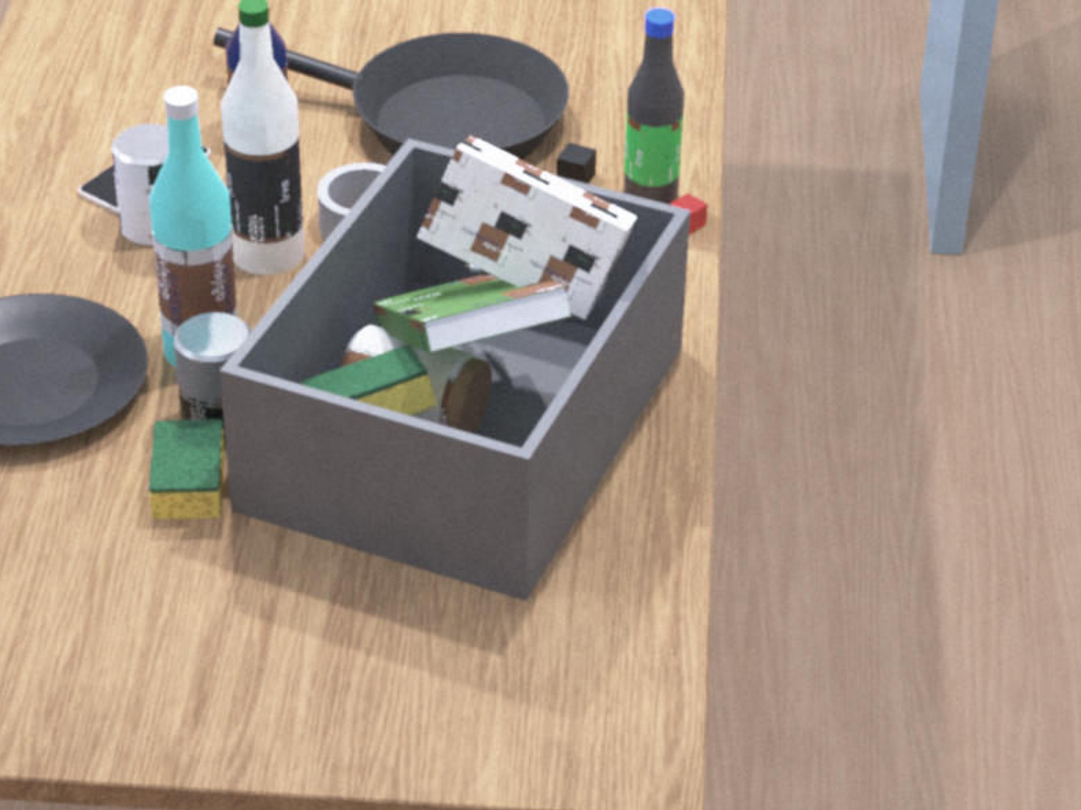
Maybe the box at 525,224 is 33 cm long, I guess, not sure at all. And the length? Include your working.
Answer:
Depth ≈ 253.7 cm
Opposite edges: (440, 184), (611, 268)
Apparent span = √((611 - 440)² + (268 - 184)²) = 191 px
Focal length ≈ 2730 px
Real span = depth · apparent span / focal length = 253.7 · 191 / 2730 = 17.7 cm
